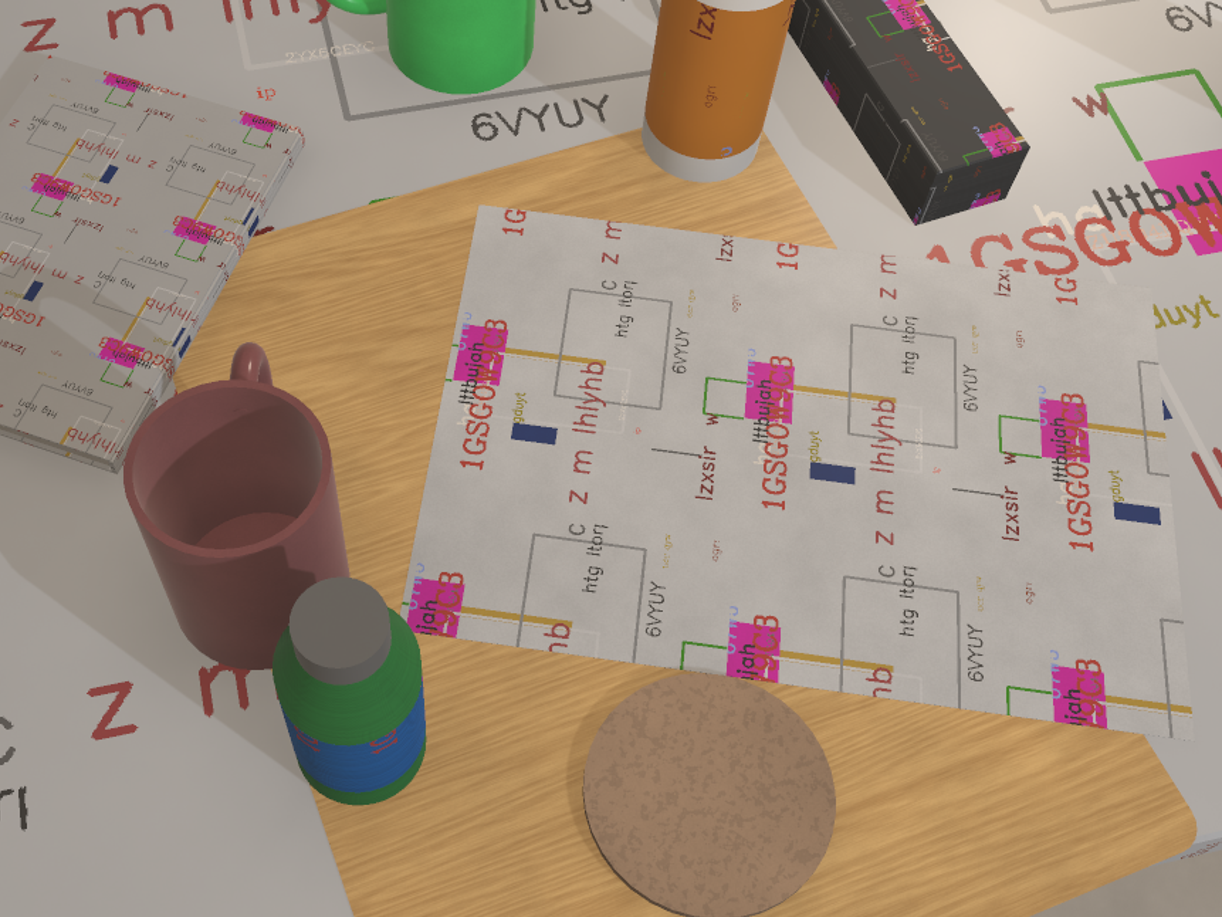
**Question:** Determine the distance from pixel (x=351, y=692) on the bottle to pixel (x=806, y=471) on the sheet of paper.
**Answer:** ~9.2 inches.

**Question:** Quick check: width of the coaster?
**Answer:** ~3.5 inches.

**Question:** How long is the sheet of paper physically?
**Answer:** ~11.7 inches.

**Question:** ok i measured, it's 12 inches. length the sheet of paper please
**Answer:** 12 inches.

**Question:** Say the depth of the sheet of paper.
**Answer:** ~23.6 inches.

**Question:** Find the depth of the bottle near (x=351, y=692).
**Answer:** ~17.9 inches.

